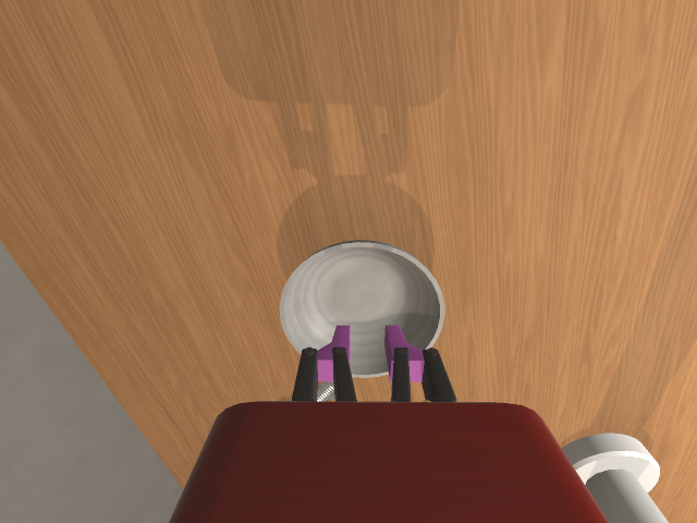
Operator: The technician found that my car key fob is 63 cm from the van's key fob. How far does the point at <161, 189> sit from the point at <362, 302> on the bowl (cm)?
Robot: 16
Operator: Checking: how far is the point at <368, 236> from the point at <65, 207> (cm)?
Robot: 21
